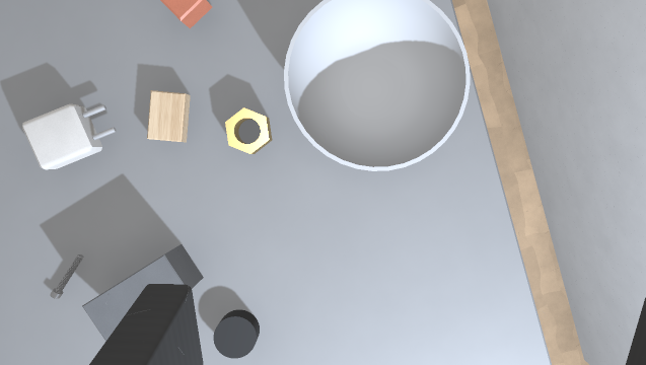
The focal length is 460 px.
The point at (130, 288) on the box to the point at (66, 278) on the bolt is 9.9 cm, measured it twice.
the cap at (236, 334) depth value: 51.4 cm
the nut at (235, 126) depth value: 50.1 cm
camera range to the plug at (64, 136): 49.7 cm
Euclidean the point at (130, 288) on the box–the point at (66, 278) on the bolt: 9.9 cm
